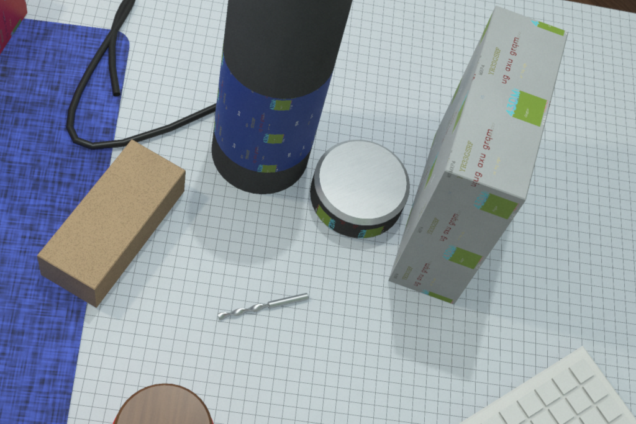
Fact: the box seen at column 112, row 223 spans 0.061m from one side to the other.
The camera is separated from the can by 0.904m.
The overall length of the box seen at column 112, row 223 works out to 0.134m.
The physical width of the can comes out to 0.083m.
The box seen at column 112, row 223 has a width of 0.061m.
